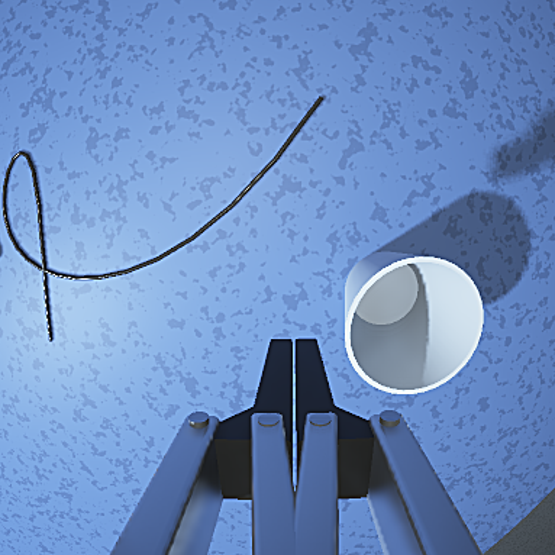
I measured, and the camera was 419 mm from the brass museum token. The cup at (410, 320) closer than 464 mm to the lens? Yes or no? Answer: Yes.
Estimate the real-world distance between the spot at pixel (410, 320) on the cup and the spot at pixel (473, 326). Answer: Approximately 71 mm.
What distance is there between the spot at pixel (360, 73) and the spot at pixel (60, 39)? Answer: Estimated: 243 mm.
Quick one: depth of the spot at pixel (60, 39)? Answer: Roughly 256 mm from the viewpoint.
